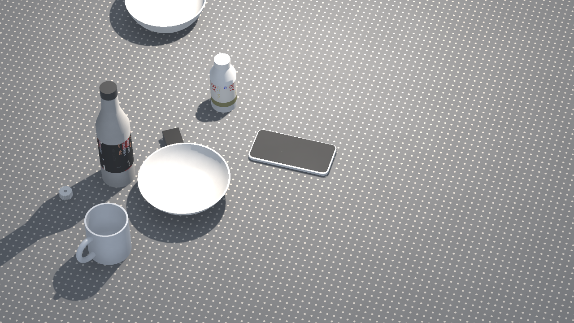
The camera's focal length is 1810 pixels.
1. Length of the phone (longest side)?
Around 0.15 m long.
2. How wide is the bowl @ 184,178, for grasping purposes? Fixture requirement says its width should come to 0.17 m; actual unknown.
I'd estimate 0.16 m.
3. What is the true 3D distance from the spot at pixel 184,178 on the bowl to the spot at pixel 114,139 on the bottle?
Estimated: 0.17 m.
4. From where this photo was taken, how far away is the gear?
Looks like 3.21 m.
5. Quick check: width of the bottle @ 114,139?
0.06 m
